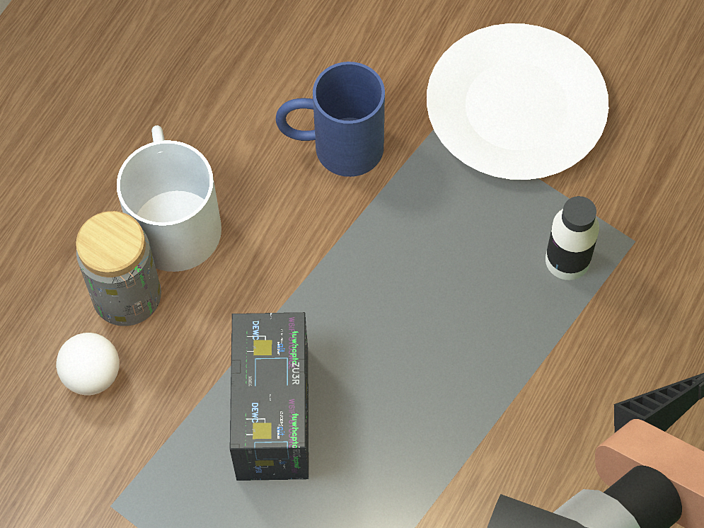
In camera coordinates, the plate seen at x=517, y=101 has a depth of 1.7 meters.
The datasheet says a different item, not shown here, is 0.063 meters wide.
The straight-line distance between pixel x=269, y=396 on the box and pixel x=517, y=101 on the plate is 0.4 meters.
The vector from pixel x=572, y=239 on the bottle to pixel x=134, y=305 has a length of 0.4 meters.
